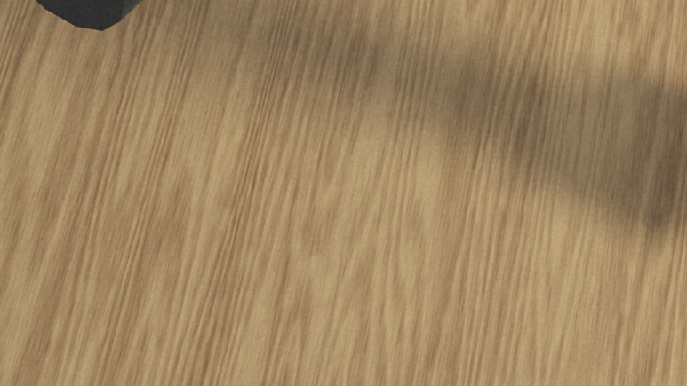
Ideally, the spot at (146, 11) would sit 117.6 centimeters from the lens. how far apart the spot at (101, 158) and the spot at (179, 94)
approximately 5.2 centimeters
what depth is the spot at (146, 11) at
approximately 134.2 centimeters
